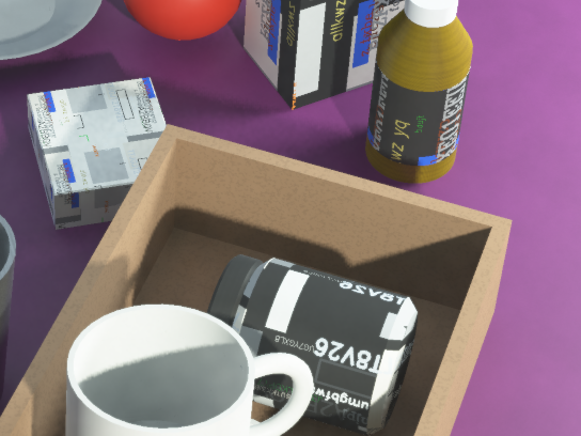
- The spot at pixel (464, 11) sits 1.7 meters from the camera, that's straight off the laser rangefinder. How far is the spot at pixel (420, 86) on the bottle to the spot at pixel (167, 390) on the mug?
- Straight line: 0.324 meters.
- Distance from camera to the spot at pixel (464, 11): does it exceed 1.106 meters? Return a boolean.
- true
